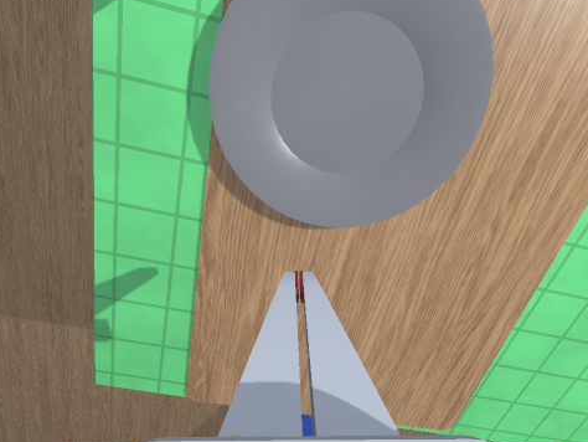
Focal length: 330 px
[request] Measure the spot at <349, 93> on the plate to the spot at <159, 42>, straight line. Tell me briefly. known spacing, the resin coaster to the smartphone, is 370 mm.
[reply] 124 mm
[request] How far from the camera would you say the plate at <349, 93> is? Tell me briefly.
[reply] Depth: 216 mm.
